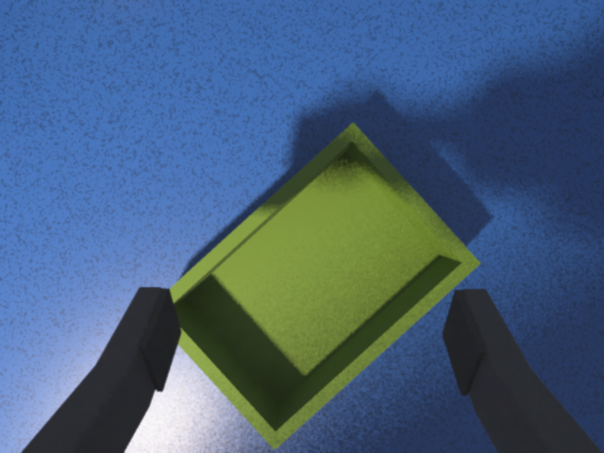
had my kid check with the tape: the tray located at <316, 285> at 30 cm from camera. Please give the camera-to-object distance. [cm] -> 30 cm
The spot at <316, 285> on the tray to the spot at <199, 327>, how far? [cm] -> 8.7 cm
